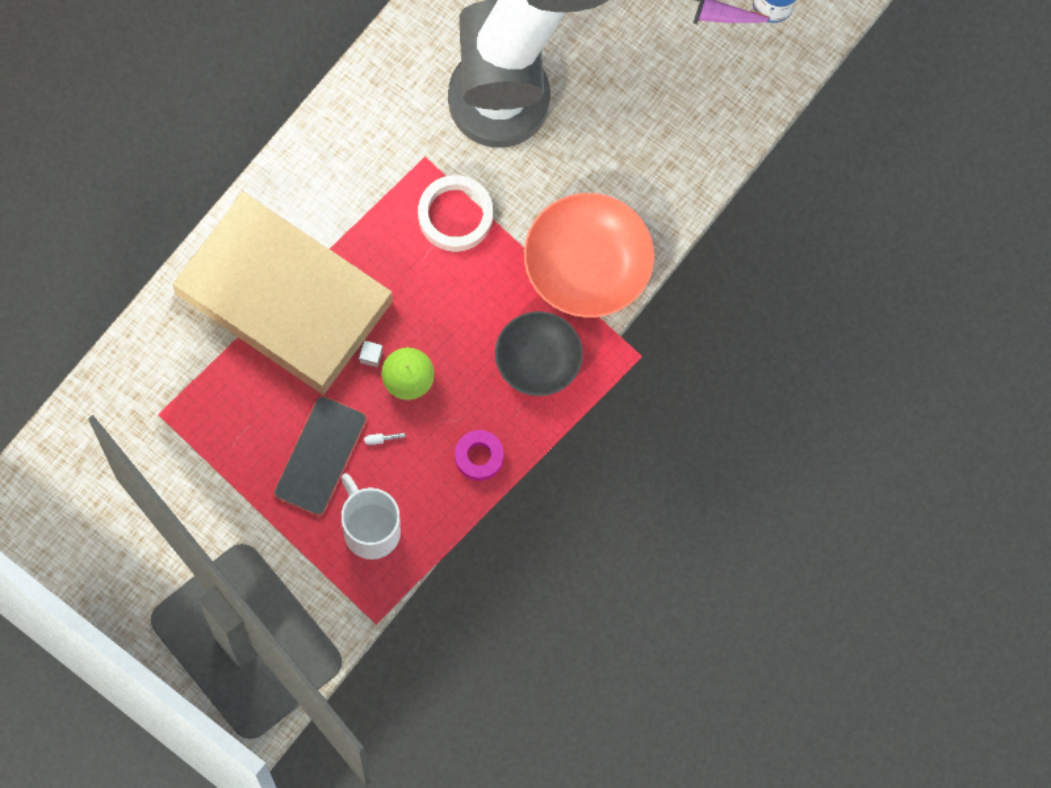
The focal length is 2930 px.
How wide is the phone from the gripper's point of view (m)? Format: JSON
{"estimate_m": 0.07}

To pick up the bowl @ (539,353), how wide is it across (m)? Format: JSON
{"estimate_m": 0.12}

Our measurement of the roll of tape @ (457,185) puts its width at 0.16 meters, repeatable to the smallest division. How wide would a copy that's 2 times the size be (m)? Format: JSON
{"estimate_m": 0.32}

